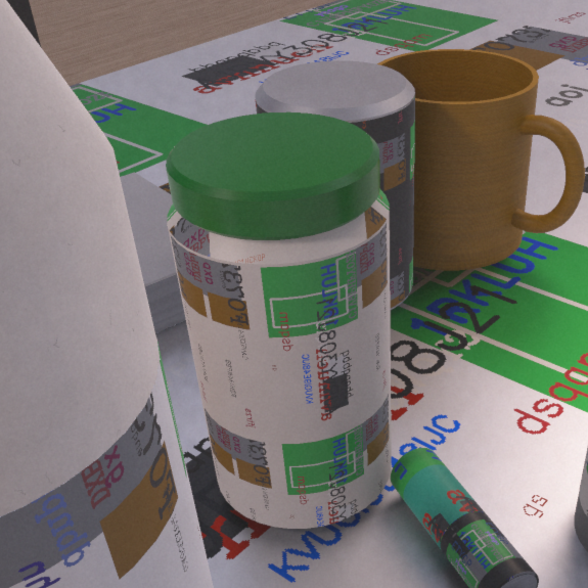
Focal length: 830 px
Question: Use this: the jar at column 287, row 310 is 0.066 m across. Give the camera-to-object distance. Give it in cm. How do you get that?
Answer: True span ≈ 6.6 cm (from the question)
Opposite edges: (186, 322), (388, 318)
Span in pixels = sqrt((388 - 186)^2 + (322 - 318)^2) = 202 px
Depth = focal length * true span / span in pixels = 830 * 6.6 / 202 = 27.1 cm
